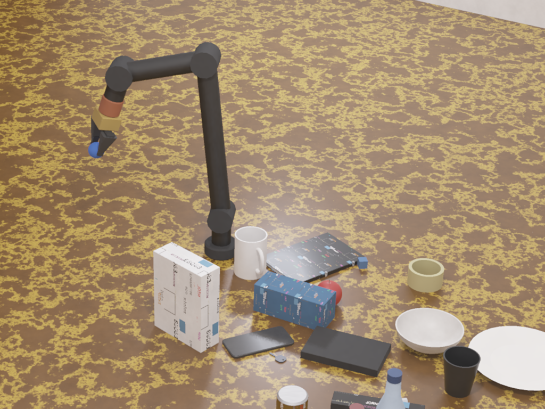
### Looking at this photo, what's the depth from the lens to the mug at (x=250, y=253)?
about 2.96 metres

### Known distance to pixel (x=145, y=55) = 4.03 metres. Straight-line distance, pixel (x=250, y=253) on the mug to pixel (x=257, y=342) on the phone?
about 0.28 metres

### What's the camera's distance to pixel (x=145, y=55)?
4.03 metres

